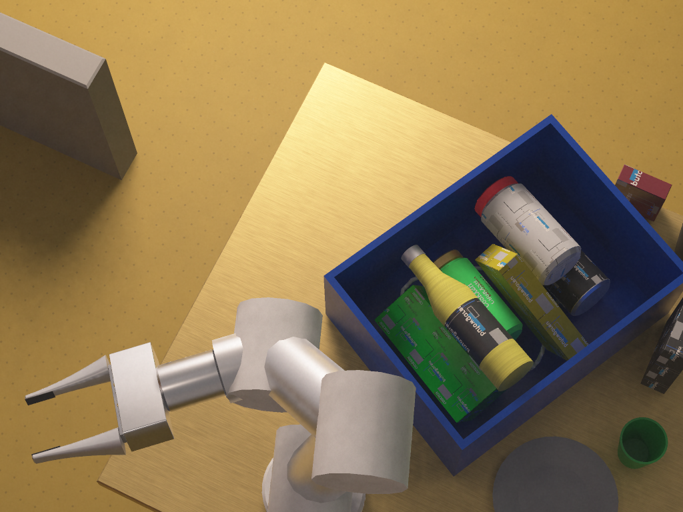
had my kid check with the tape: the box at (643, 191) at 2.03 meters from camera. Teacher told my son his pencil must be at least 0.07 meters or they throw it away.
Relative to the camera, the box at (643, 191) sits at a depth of 2.03 meters.
